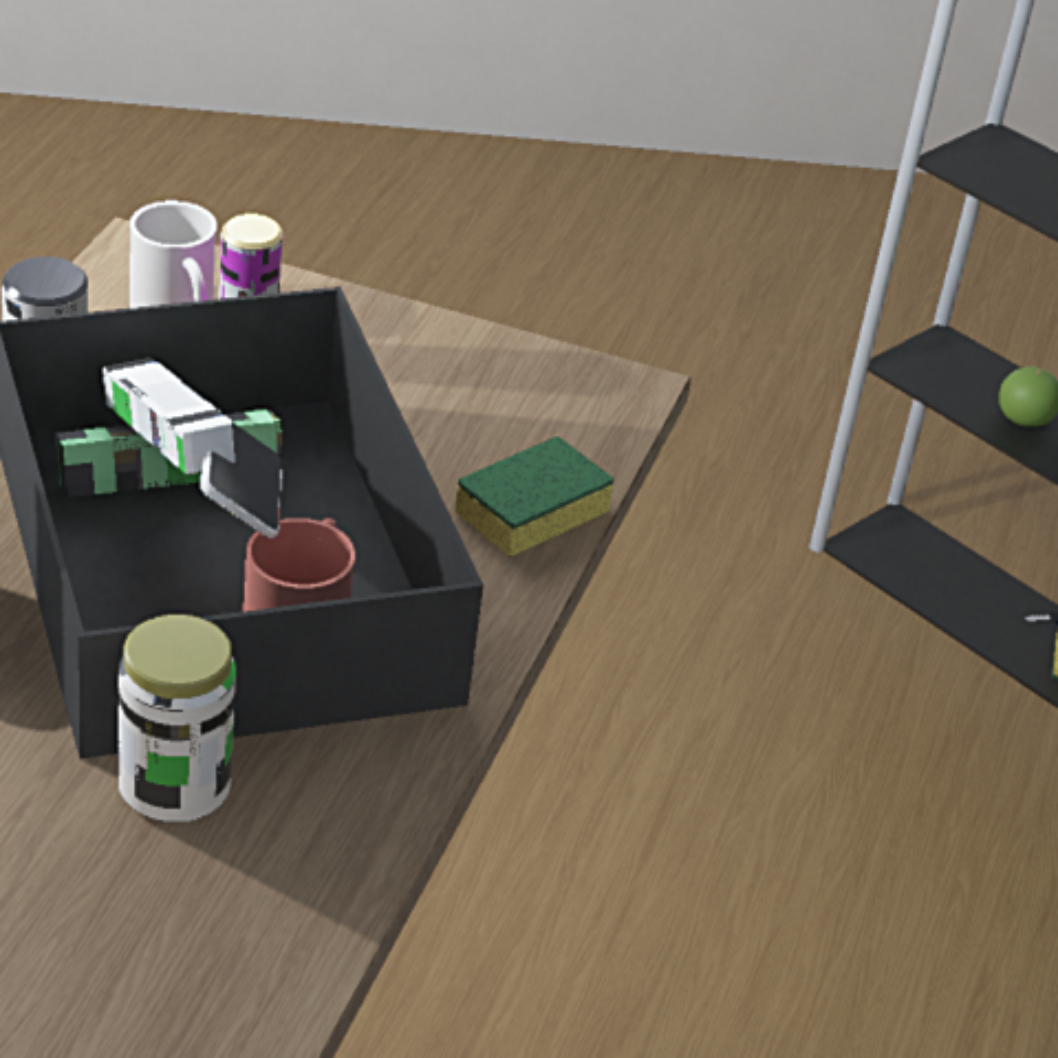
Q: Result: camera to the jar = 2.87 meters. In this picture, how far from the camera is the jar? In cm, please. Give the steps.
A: Distance from the camera = 287.0 cm (as stated)
So the depth is 287.0 cm.
